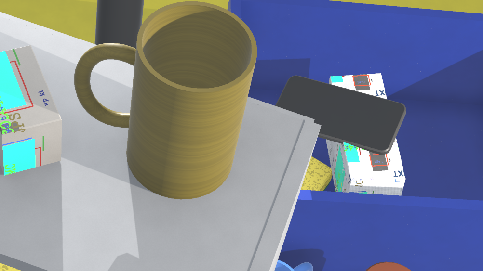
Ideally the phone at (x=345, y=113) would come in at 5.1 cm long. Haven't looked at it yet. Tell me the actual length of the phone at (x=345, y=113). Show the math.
Depth ≈ 130.4 cm
Endpoints: (279, 97), (398, 131)
Apparent size = √((398 − 279)² + (131 − 97)²) = 124 px
Focal length ≈ 1100 px
True size = depth × apparent size ÷ focal length = 130.4 × 124 ÷ 1100 = 14.7 cm
